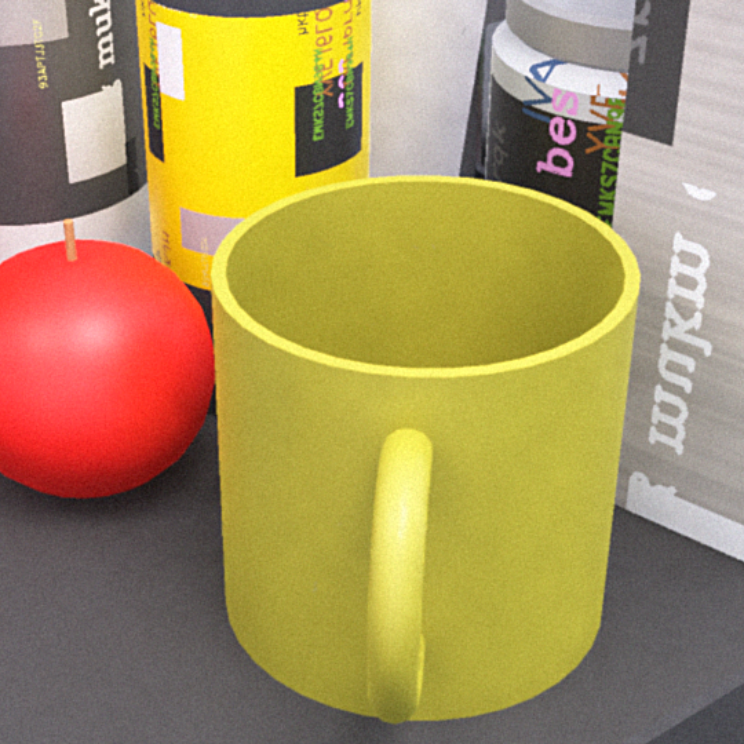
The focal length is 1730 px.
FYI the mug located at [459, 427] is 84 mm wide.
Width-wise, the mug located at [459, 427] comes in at 84 mm.
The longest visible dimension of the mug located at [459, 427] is 122 mm.
